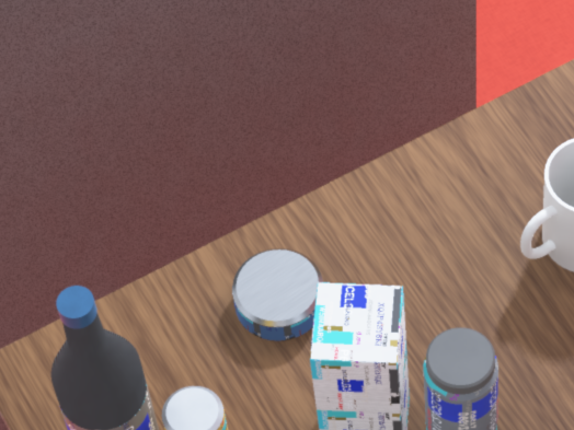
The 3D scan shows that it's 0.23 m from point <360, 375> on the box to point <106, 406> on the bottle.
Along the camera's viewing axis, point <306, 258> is 2.29 m out.
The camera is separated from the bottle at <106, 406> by 2.03 m.
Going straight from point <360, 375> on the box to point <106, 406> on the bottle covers 0.23 m.
